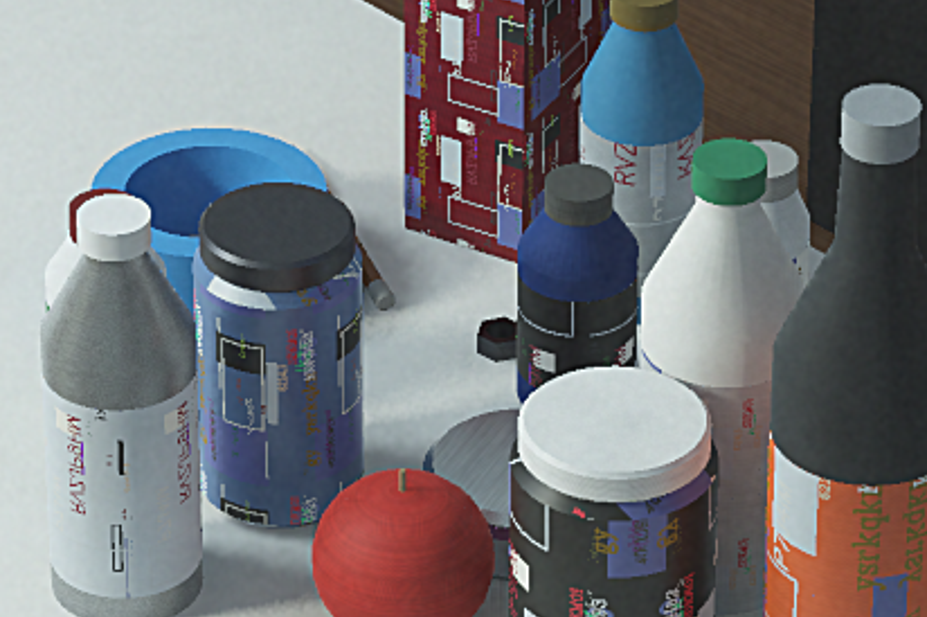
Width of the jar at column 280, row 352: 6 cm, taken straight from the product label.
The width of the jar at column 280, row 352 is 6 cm.
